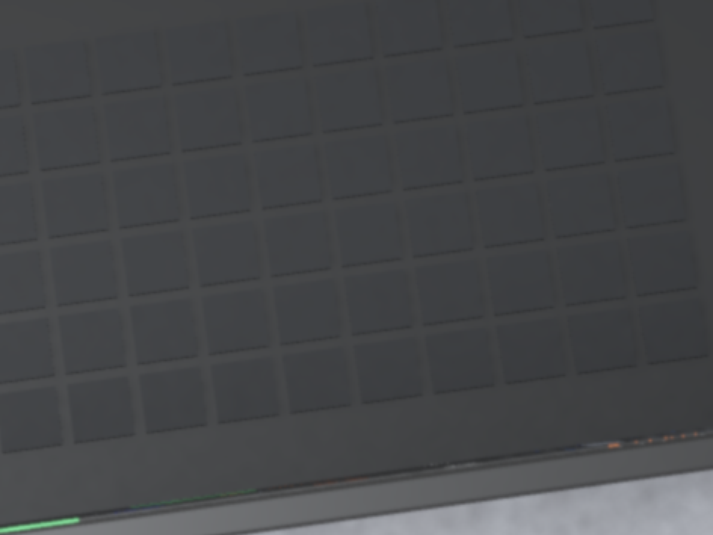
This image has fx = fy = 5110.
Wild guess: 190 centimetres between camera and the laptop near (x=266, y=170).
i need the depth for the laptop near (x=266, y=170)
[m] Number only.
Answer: 1.36
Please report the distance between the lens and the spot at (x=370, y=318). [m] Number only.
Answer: 1.35
